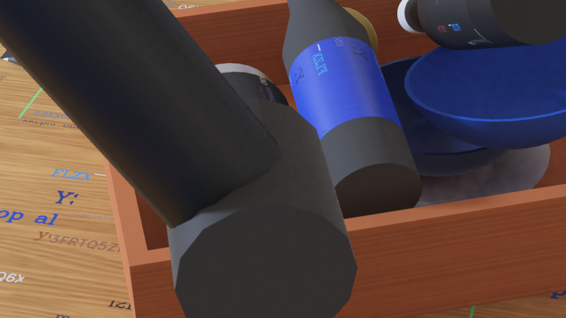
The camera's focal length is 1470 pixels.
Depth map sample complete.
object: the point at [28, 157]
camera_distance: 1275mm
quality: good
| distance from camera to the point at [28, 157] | 1275mm |
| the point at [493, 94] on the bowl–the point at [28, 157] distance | 401mm |
